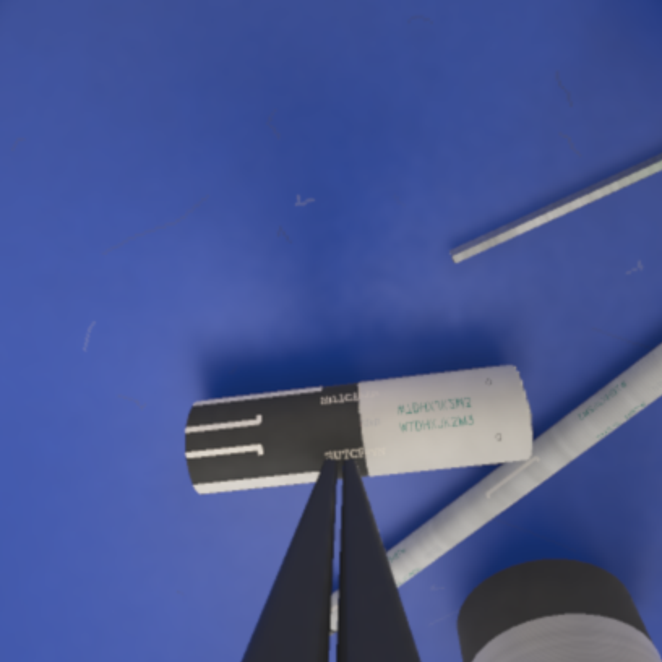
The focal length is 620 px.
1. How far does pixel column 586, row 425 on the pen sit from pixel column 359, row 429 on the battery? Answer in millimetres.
Somewhere around 48mm.
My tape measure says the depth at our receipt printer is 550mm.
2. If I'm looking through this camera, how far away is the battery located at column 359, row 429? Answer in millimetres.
The battery located at column 359, row 429 sits about 116mm away.
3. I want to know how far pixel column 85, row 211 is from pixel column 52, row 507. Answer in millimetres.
Roughly 76mm.
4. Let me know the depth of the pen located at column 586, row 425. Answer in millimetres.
127mm.
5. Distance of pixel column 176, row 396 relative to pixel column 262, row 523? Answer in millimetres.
Around 40mm, point to point.
